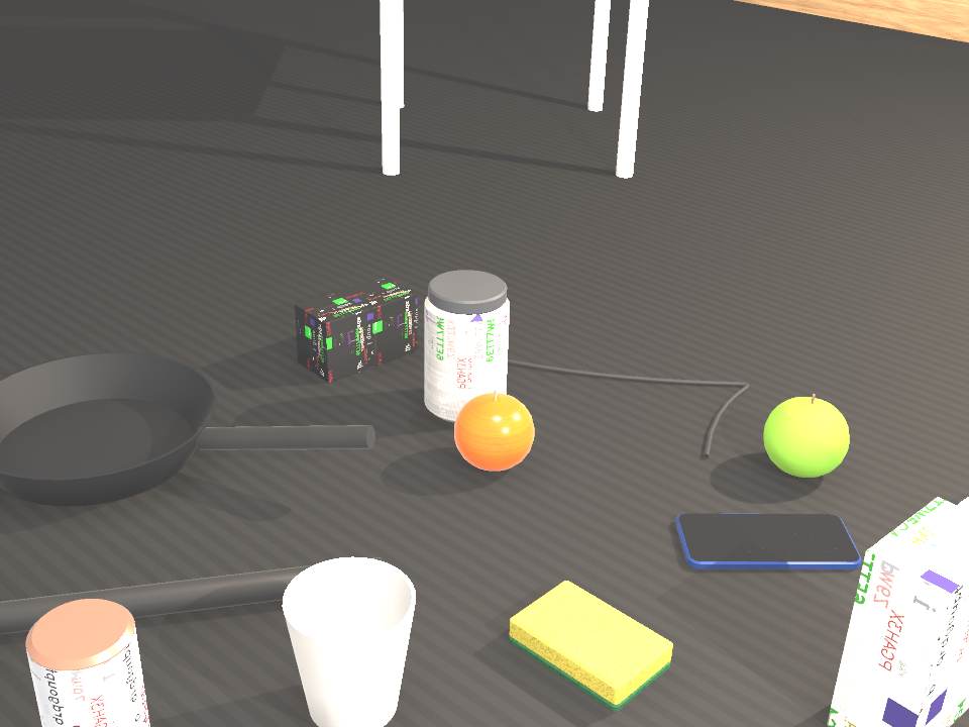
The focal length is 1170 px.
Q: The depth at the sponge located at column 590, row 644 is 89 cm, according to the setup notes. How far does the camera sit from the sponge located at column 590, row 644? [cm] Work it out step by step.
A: Depth = 89.0 cm, as given
There's nothing to calculate: the depth is 89.0 cm.
